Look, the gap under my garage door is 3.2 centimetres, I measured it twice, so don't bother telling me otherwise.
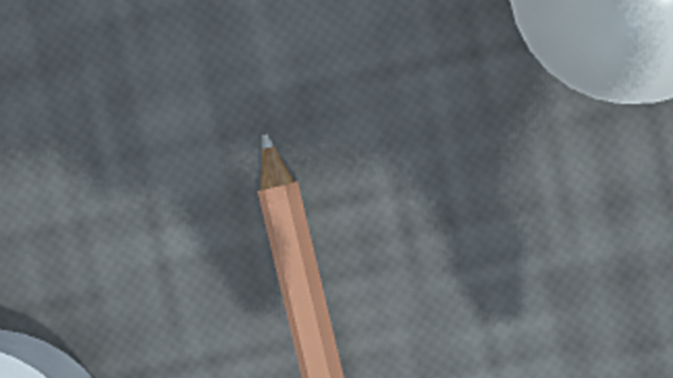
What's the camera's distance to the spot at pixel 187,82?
About 17.8 centimetres.
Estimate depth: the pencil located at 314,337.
About 17.1 centimetres.
